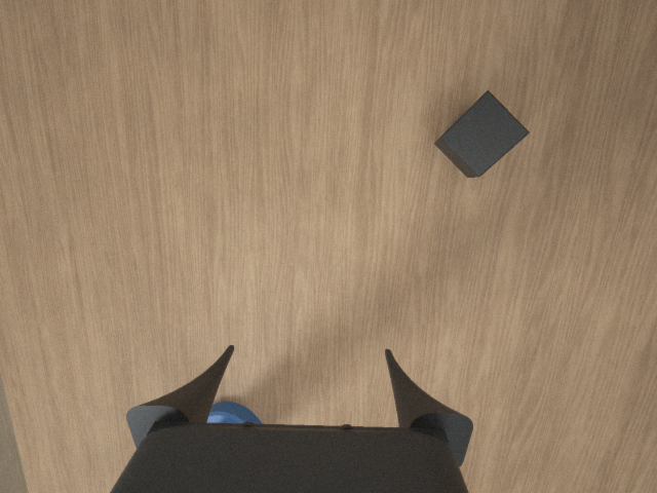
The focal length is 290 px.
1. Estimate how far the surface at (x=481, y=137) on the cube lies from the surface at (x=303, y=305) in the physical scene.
around 22.3 centimetres
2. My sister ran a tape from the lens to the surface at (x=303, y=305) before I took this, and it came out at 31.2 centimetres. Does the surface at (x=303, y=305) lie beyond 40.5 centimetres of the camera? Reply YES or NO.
NO
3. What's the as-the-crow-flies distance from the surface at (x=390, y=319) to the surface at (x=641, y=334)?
around 20.8 centimetres
